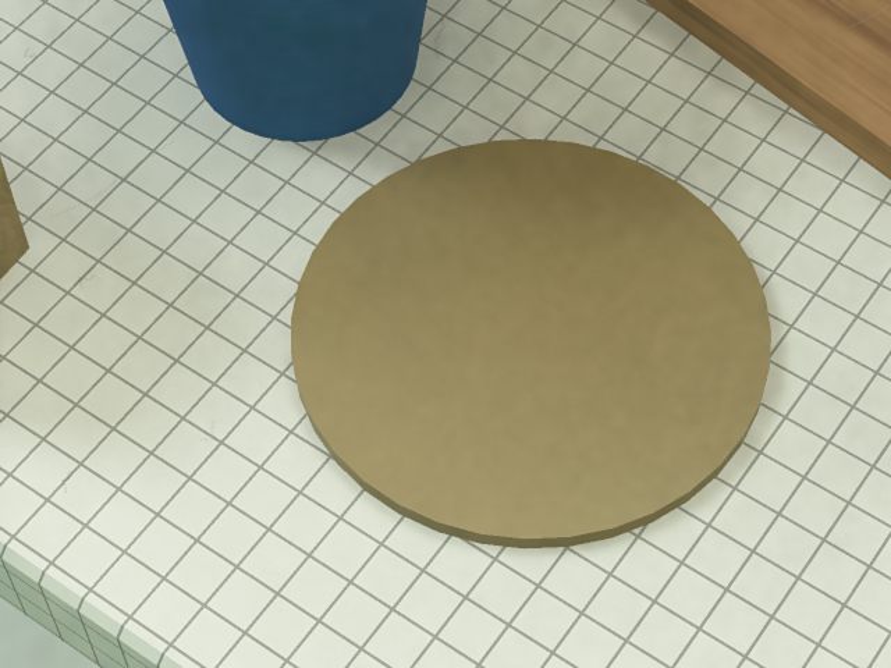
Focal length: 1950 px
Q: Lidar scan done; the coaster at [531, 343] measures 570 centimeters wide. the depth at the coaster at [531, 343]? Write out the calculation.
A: 570 centimeters can't be right, so I'll go by the picture.
Actual size ≈ 9.7 cm
Edges: (291, 343), (770, 343)
Size in pixels = 770 − 291 = 479 px
Depth = focal length × actual size ÷ size in pixels = 1950 × 9.7 ÷ 479 = 39.5 cm
